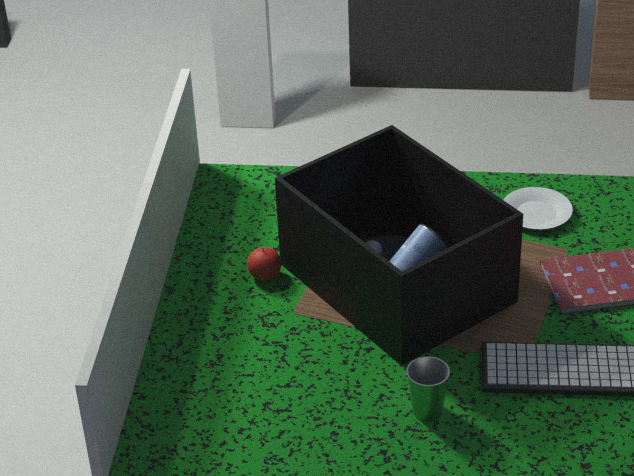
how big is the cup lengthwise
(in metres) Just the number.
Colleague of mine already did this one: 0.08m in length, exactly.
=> 0.08
